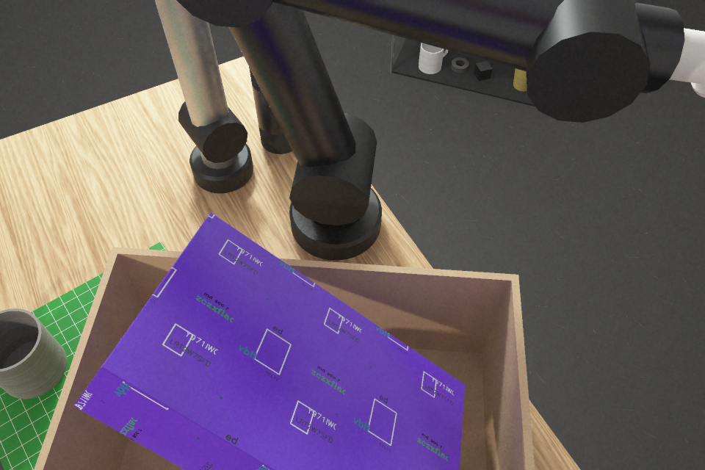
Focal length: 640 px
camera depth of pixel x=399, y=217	1892 millimeters
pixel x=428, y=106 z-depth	2160 millimeters
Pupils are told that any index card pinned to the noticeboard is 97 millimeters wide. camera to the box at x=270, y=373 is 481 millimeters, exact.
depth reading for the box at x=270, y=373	481 millimeters
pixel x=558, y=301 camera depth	1734 millimeters
